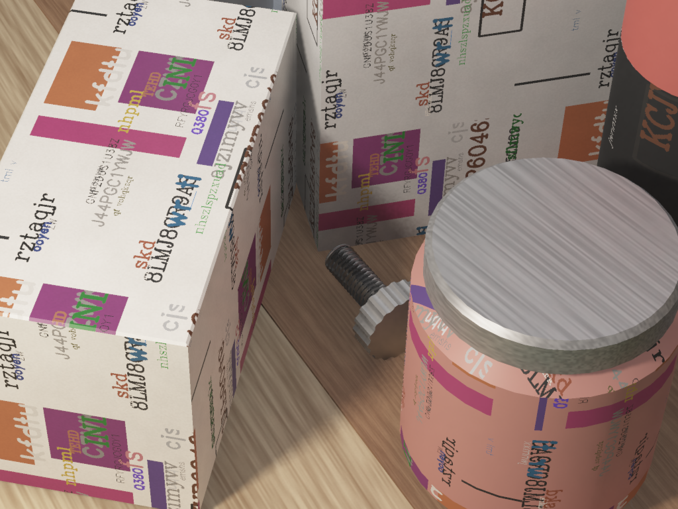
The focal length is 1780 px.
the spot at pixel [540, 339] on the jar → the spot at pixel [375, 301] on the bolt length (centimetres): 11.2
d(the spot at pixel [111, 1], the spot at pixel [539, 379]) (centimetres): 21.3
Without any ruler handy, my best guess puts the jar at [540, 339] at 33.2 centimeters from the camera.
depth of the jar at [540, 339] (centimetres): 50.9
